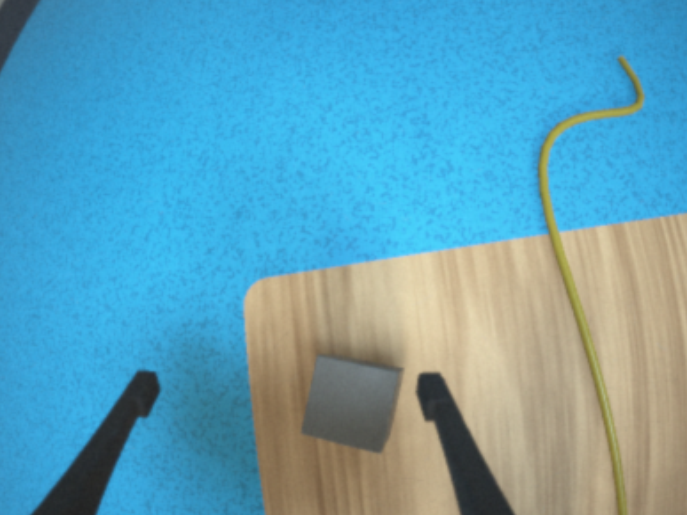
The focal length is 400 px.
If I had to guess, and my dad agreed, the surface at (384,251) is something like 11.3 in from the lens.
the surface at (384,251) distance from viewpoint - 8.2 in.
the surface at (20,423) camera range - 9.4 in.
